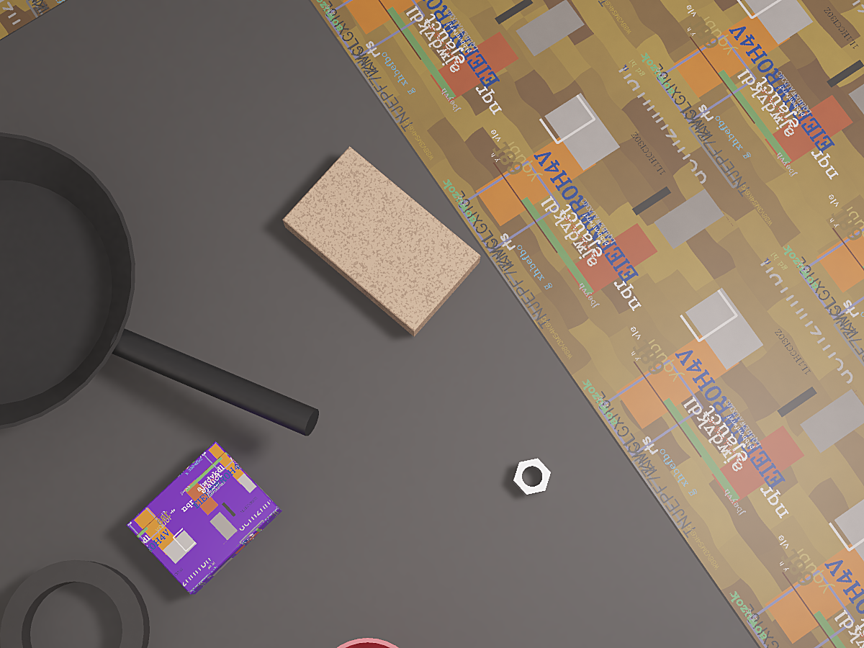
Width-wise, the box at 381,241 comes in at 0.083m.
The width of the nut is 0.026m.
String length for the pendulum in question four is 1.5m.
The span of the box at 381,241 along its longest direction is 0.141m.
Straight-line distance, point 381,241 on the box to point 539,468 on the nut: 0.219m.
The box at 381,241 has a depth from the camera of 1.104m.
